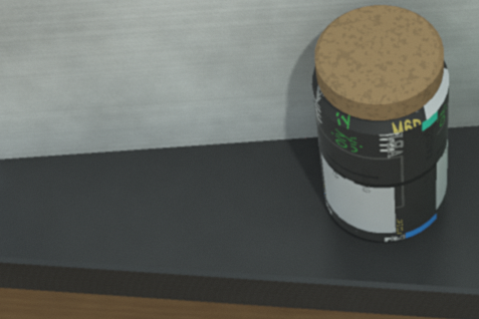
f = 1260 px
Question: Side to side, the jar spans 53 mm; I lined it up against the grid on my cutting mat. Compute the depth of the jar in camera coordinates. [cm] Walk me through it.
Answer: Actual span ≈ 5.3 cm (as stated)
Endpoints: (316, 123), (447, 123)
Span in the image = 447 − 316 = 131 px
Distance from the camera = focal length × actual span ÷ span in the image = 1260 × 5.3 ÷ 131 = 51.0 cm
